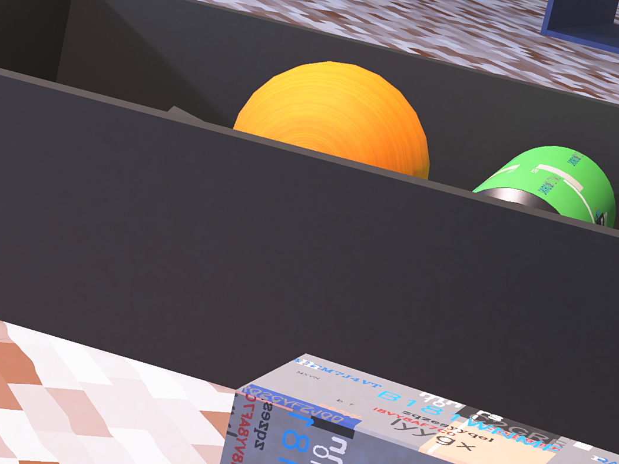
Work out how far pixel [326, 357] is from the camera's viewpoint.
57.8 cm

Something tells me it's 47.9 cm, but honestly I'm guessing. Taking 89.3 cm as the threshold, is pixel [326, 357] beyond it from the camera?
No

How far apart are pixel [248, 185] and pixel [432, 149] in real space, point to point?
29 cm

